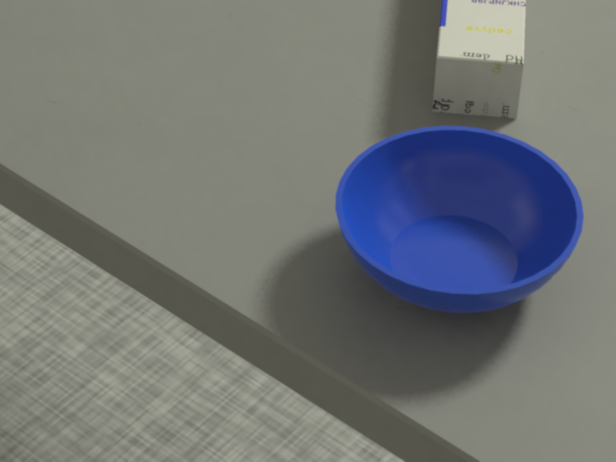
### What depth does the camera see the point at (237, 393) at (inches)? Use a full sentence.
The z-distance from the camera to the point at (237, 393) is 72.4 inches.

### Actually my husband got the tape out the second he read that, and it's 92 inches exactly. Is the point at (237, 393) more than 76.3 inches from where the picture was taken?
Yes.

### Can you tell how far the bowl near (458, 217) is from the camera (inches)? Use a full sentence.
Relative to the camera, the bowl near (458, 217) sits at a depth of 44.8 inches.

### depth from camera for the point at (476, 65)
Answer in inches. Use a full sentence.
The distance between the lens and the point at (476, 65) is 46.8 inches.

